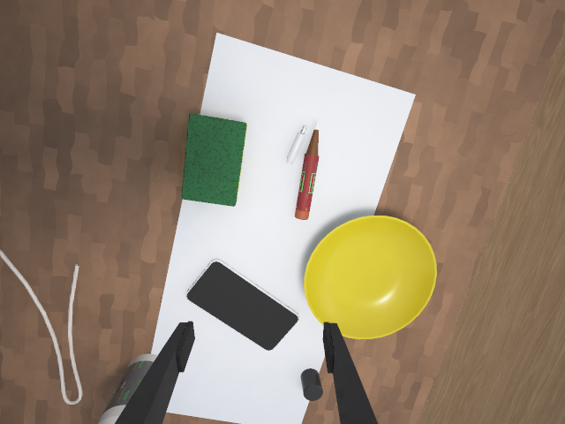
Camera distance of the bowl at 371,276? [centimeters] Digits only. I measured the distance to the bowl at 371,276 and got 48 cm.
48
